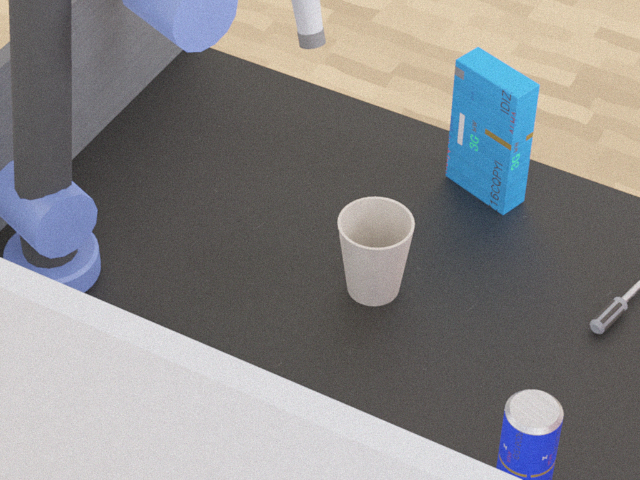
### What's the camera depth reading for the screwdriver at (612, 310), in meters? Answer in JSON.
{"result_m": 1.64}

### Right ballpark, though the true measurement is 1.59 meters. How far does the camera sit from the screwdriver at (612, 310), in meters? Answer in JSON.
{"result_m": 1.59}

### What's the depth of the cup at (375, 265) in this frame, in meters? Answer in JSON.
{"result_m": 1.56}

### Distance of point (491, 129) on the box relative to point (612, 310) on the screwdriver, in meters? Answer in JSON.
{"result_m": 0.24}

